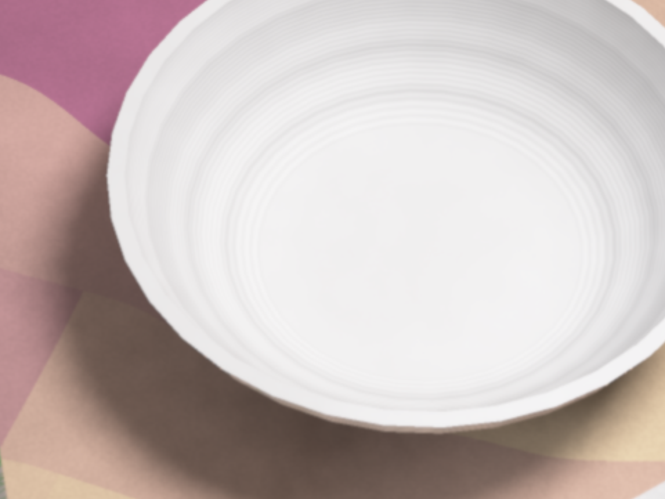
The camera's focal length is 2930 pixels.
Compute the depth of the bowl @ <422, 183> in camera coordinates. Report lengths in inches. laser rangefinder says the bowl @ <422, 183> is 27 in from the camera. 27
